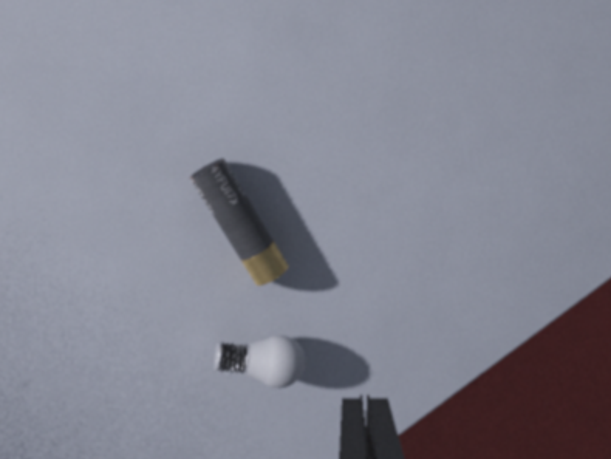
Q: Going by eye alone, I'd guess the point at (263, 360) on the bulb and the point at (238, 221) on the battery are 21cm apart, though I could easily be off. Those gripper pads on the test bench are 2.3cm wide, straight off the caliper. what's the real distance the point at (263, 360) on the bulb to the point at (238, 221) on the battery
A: 7.9cm
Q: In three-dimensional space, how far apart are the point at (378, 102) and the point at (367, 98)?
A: 0.7cm
